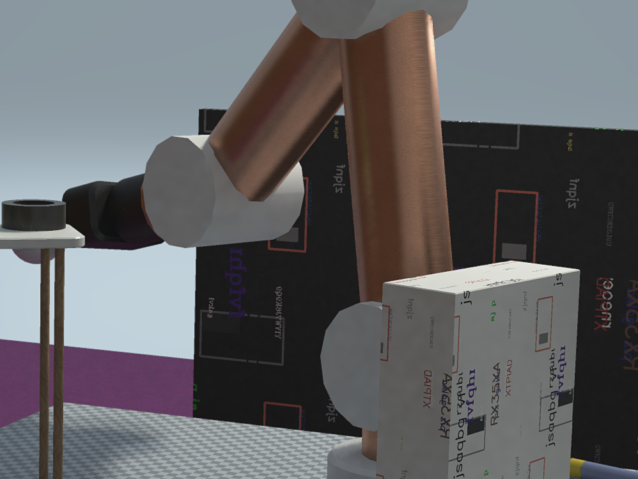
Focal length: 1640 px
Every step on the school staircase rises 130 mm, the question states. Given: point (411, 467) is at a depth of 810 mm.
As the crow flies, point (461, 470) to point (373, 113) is 237 mm.
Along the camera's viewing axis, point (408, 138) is 946 mm out.
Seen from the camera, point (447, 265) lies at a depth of 960 mm.
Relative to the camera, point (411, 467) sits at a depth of 810 mm.
